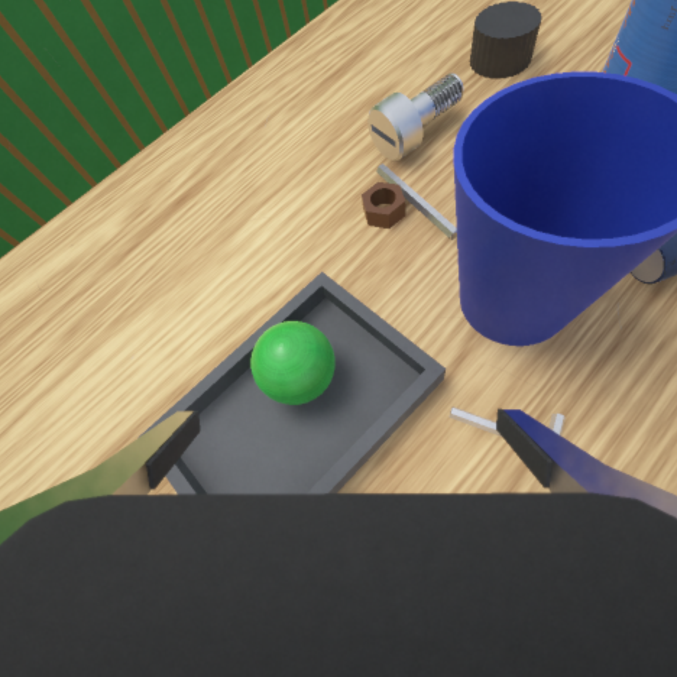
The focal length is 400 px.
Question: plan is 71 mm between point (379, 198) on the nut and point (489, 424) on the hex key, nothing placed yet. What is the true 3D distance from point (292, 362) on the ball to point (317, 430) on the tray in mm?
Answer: Approx. 46 mm.

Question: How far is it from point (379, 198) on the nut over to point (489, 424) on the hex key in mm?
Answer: Approx. 162 mm.

